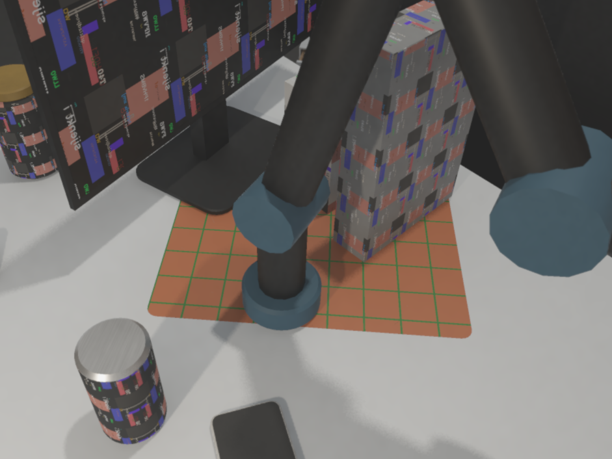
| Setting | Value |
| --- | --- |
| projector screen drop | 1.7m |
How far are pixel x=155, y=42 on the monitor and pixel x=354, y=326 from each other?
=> Approximately 0.396m
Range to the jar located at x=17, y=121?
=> Approximately 0.786m
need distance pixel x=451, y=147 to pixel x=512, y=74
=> Approximately 0.416m
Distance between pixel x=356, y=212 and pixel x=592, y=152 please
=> Approximately 0.362m
